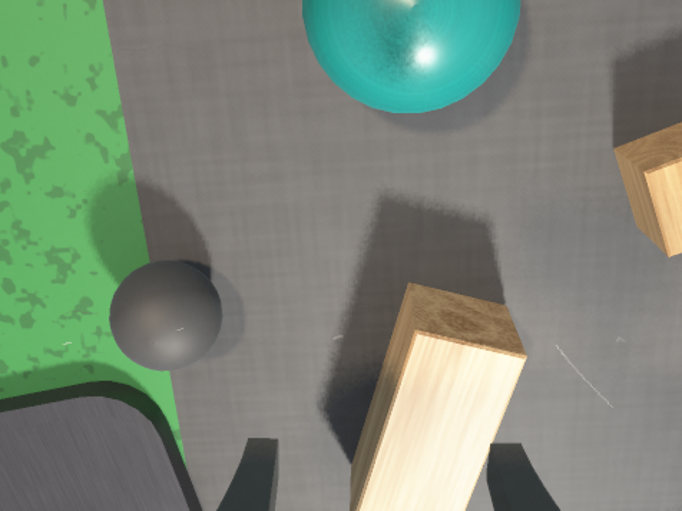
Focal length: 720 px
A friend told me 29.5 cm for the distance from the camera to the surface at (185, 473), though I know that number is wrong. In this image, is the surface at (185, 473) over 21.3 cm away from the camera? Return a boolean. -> True
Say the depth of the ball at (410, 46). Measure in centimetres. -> 16.7
